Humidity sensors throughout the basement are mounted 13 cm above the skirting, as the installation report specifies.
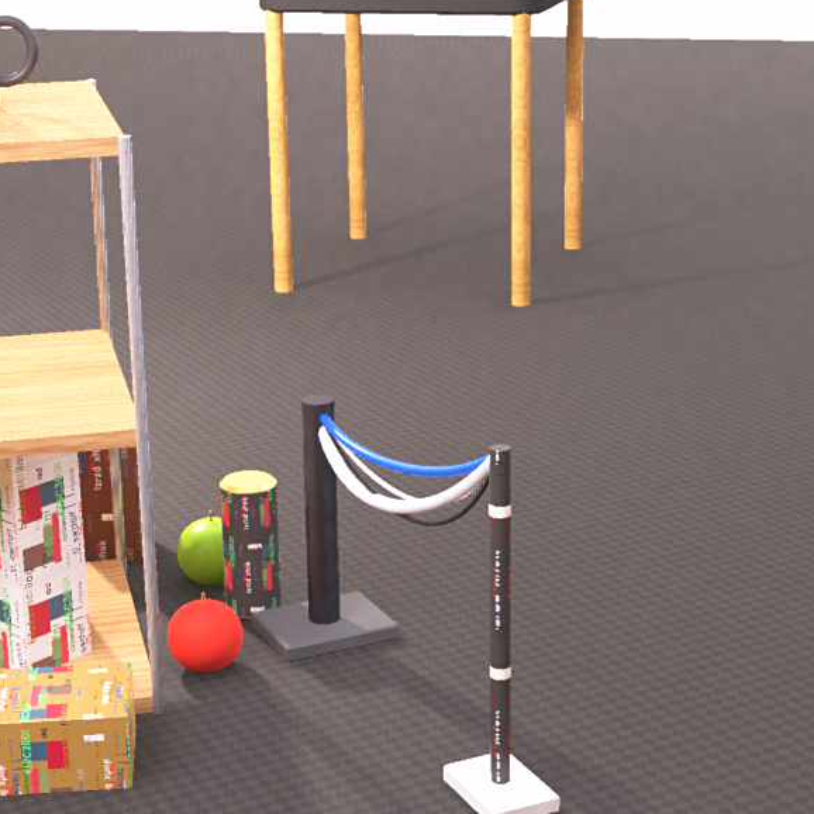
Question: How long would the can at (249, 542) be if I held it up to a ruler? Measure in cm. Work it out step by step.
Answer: Depth ≈ 180.2 cm
Endpoints: (247, 471), (253, 611)
Size in pixels = √((253 - 247)² + (611 - 471)²) = 140 px
Focal length ≈ 1920 px
Physical size = depth × size in pixels / focal length = 180.2 × 140 / 1920 = 13.1 cm
